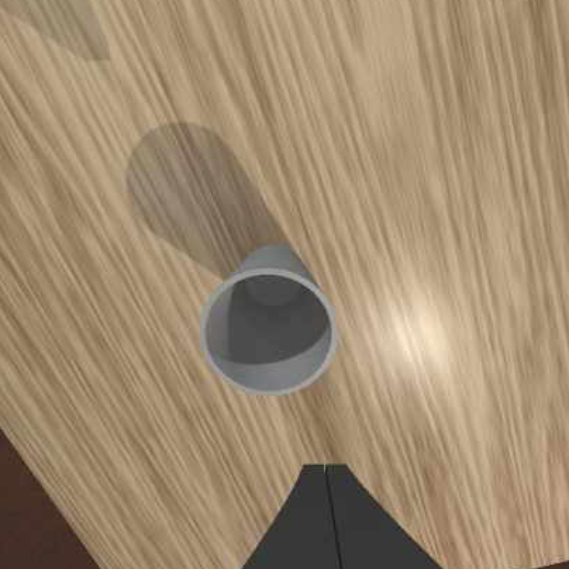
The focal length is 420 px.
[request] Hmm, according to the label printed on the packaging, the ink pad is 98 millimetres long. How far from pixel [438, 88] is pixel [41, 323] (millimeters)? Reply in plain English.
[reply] Around 332 millimetres.
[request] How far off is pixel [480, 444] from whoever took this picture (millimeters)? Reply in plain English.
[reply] Close to 358 millimetres.
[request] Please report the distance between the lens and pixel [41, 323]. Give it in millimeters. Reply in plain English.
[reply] 327 millimetres from the camera.
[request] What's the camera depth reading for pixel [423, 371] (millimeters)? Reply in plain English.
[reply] Roughly 338 millimetres.
